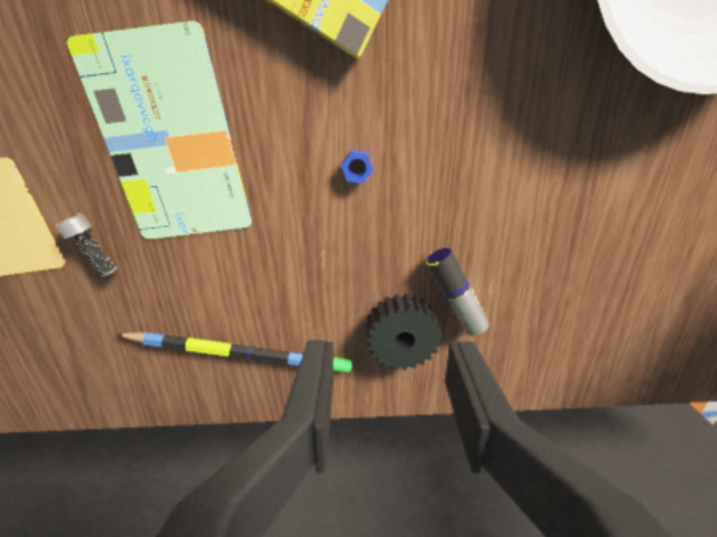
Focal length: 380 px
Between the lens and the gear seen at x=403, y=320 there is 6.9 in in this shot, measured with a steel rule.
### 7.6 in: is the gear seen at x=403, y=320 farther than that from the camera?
no

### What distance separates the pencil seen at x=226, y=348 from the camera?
7.5 in

